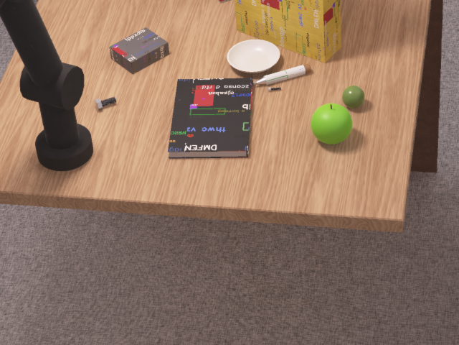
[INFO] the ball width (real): 0.04 m.
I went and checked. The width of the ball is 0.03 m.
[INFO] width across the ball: 0.03 m.
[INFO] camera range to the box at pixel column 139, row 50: 2.06 m.
